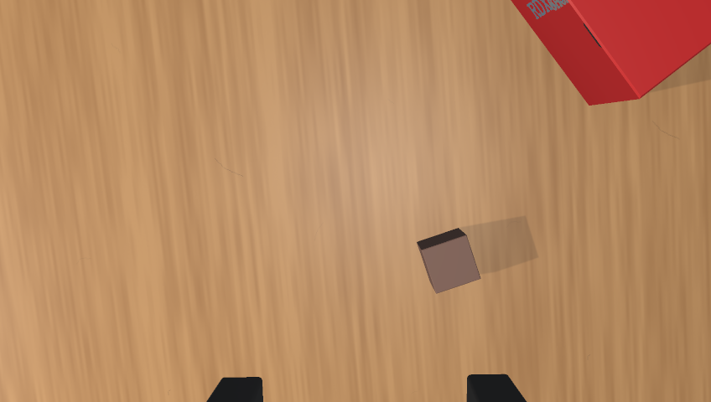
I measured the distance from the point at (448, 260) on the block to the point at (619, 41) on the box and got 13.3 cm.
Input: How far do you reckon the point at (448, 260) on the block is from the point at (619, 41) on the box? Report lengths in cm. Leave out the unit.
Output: 13.3
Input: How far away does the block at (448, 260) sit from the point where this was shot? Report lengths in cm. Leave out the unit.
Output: 31.5
